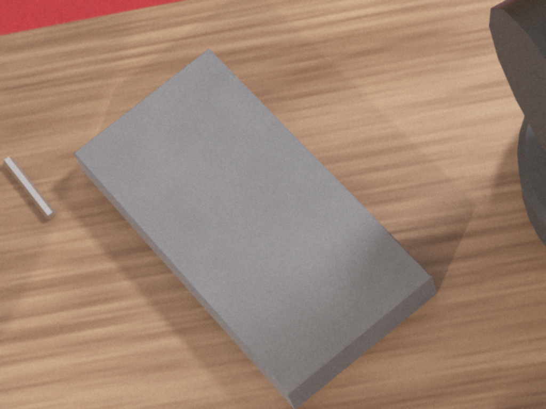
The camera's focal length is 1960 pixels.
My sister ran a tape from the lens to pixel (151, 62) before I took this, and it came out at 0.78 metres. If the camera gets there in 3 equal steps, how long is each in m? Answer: 0.26 metres.
